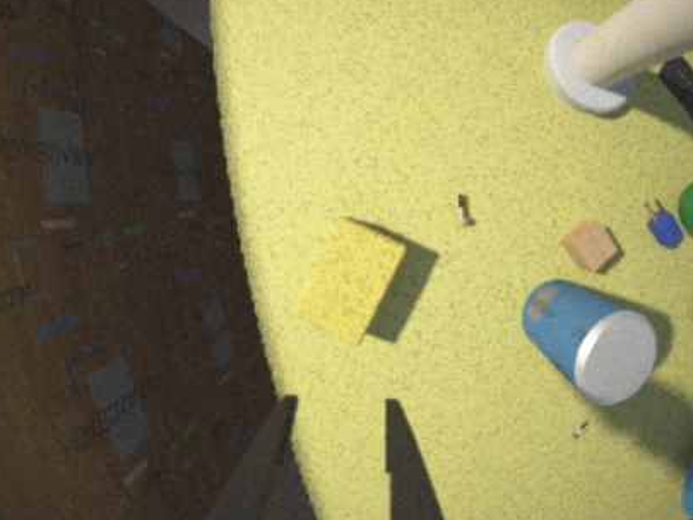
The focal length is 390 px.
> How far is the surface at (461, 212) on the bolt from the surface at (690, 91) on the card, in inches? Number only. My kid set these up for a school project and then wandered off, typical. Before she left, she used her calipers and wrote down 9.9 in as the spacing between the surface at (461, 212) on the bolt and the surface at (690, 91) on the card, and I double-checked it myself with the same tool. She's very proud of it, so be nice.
9.9
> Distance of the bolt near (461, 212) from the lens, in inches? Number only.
10.1
